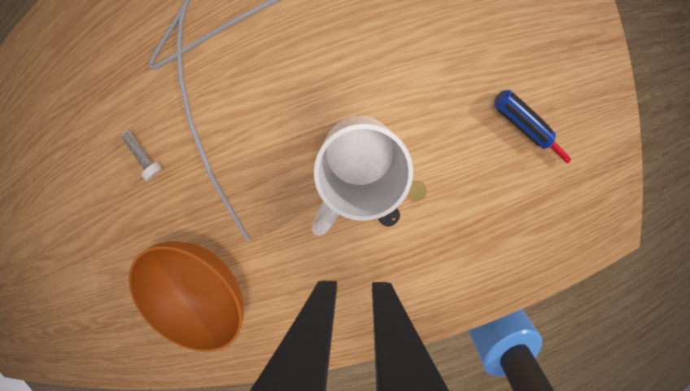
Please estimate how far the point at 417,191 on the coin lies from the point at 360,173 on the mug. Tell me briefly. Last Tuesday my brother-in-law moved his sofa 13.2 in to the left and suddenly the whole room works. Just about 2.3 in.
